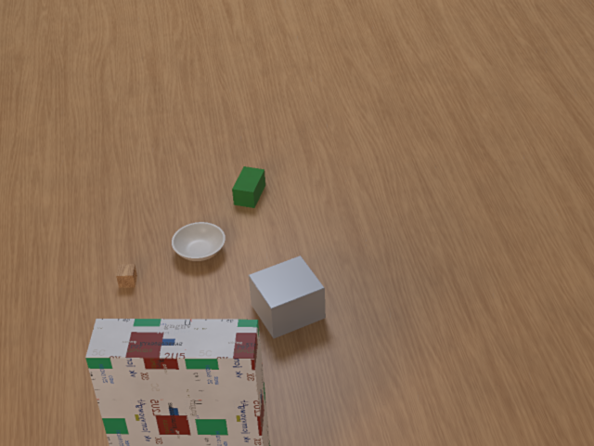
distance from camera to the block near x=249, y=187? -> 1693 millimeters.
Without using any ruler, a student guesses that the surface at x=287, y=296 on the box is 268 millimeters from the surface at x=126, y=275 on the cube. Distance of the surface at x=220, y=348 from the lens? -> 1055 millimeters.
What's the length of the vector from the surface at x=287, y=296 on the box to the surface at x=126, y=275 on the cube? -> 271 millimeters.
